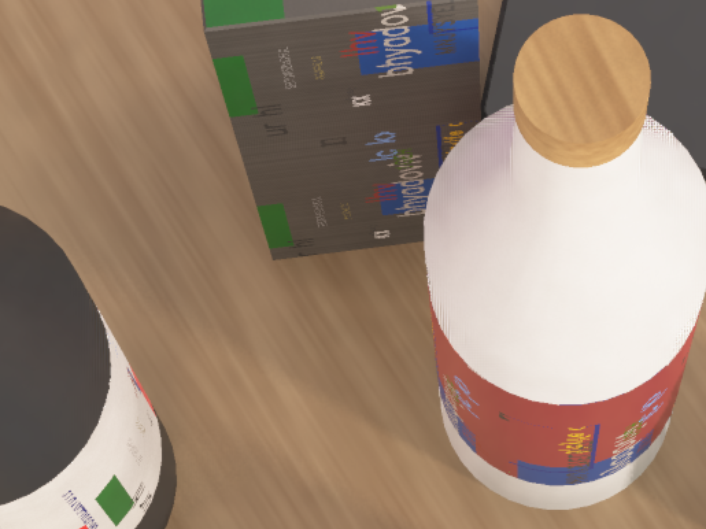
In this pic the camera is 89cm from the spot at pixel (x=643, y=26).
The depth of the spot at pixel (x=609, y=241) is 64cm.
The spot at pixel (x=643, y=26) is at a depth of 89cm.
